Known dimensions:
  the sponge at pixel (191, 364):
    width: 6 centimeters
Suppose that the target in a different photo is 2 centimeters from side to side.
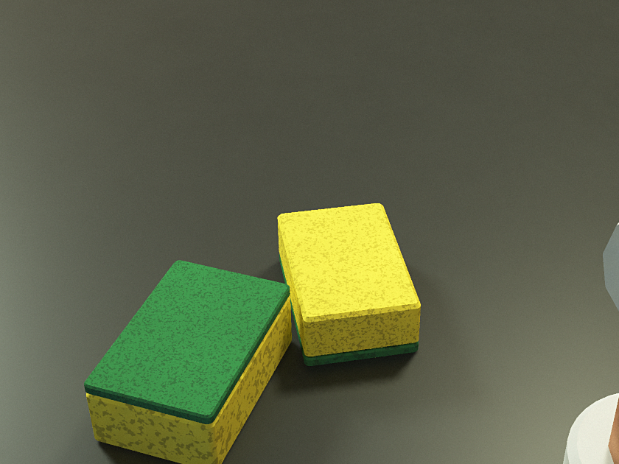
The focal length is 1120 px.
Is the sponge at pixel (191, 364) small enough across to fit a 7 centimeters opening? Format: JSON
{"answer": true}
